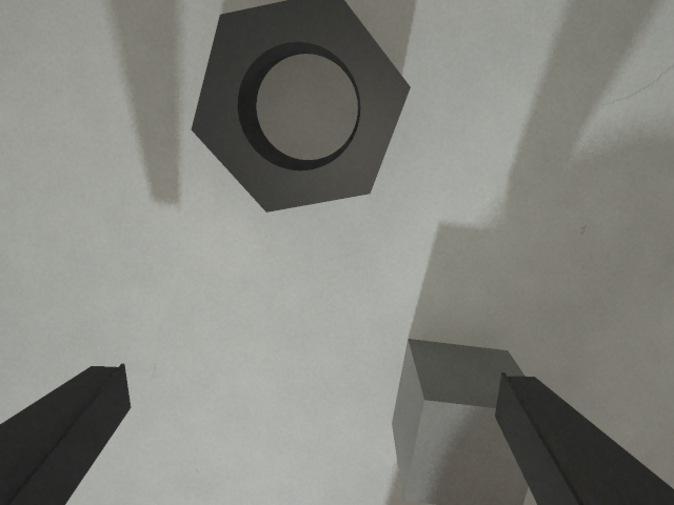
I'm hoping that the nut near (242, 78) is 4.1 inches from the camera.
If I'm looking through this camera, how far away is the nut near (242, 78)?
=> 3.5 inches.
